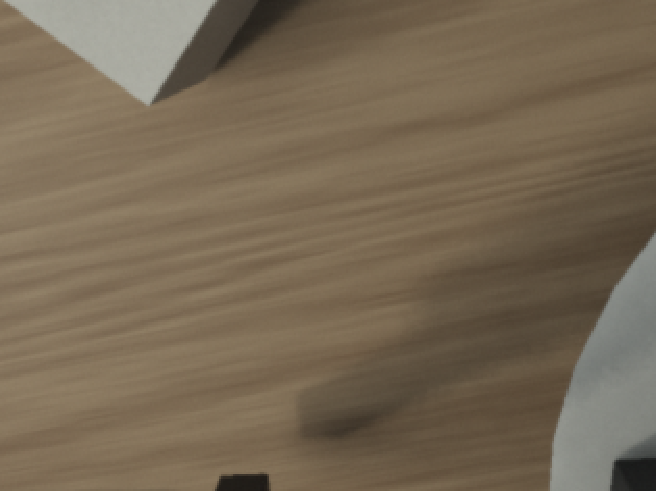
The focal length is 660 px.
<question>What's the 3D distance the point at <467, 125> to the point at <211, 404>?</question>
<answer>About 7.8 cm apart.</answer>
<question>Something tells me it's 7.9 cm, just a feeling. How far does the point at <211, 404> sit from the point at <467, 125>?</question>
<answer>About 7.8 cm.</answer>
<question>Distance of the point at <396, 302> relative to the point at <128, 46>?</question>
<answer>That's roughly 6.7 cm.</answer>
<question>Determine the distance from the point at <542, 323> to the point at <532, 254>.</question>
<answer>Estimated: 1.5 cm.</answer>
